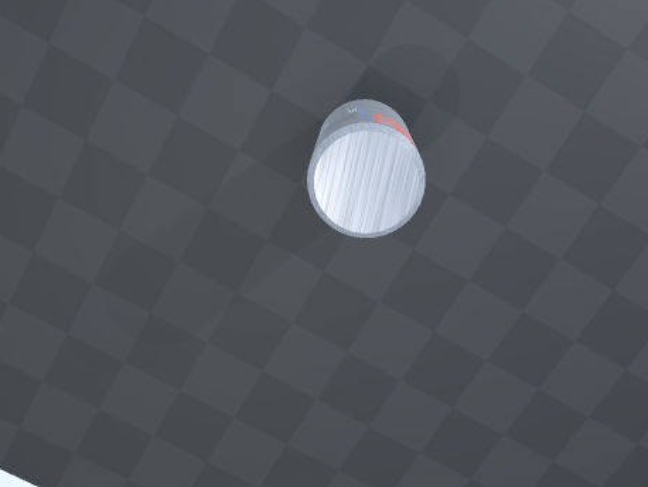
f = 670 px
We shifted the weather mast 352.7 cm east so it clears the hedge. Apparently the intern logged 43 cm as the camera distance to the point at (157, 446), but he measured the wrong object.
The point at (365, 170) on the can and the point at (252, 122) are 14.6 cm apart.
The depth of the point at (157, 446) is 57.3 cm.
